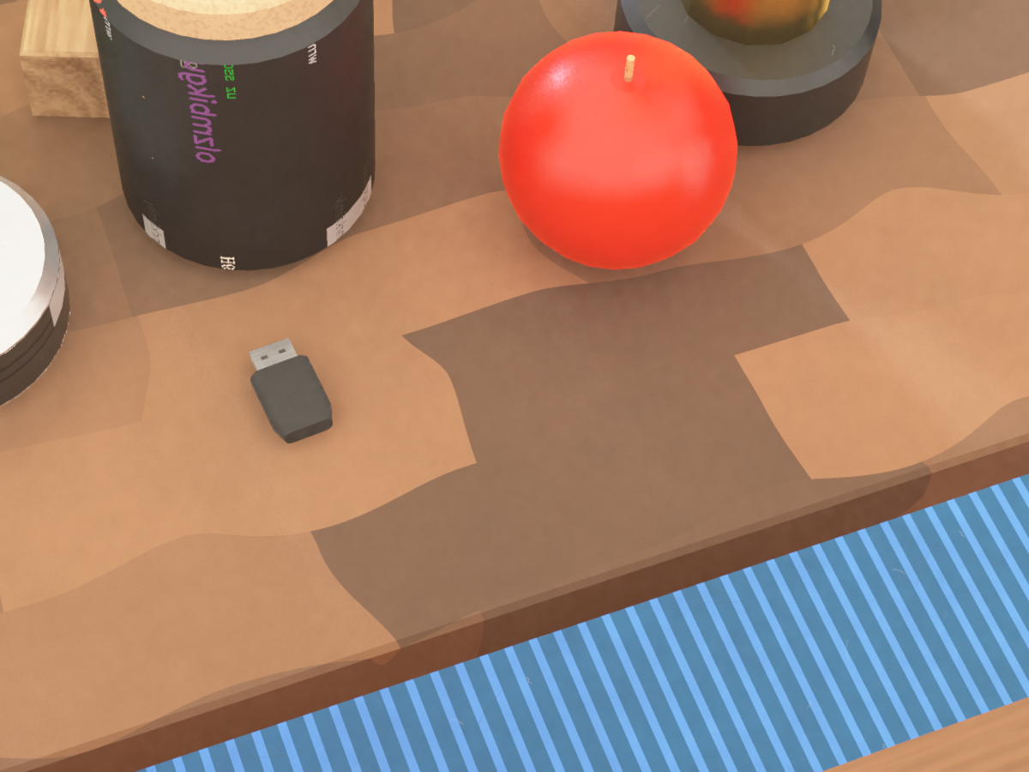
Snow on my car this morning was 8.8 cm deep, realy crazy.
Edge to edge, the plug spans 2.1 cm.
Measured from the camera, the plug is 68 cm away.
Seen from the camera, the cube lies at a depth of 72 cm.
